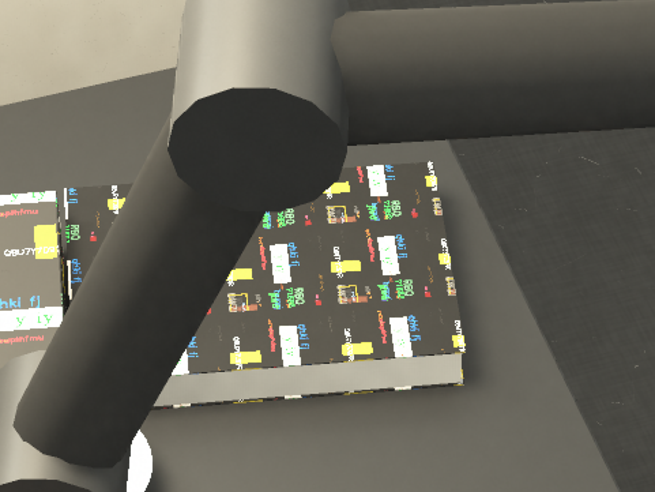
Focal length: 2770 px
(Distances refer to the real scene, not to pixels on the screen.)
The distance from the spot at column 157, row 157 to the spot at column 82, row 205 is 49.1 cm.
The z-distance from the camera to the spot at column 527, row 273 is 263.9 cm.
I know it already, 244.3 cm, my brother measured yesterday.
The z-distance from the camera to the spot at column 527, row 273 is 244.3 cm.
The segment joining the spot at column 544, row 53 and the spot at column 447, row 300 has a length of 42.3 cm.
